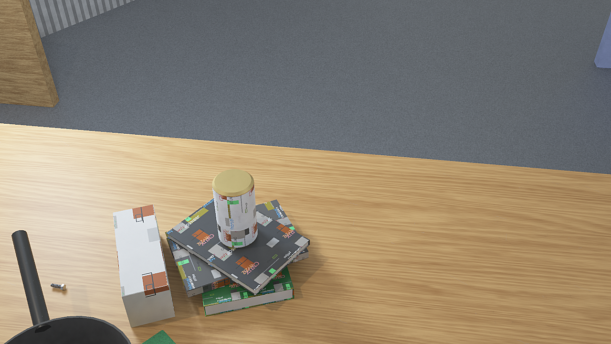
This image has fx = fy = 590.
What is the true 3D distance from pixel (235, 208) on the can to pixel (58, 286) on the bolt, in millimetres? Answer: 334 mm
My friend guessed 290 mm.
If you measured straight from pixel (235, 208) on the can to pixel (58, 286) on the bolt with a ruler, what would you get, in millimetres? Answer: 334 mm
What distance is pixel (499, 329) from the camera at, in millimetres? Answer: 927 mm
